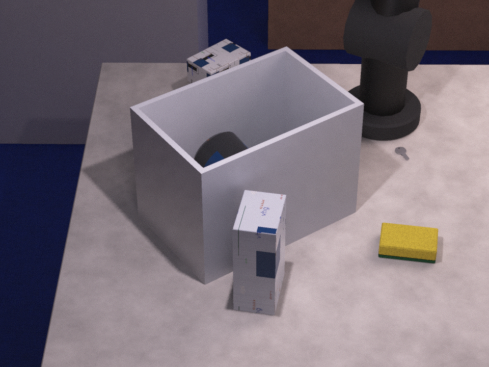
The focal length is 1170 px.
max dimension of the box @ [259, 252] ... 0.18 metres.
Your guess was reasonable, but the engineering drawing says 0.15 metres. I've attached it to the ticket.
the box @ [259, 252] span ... 0.15 metres.
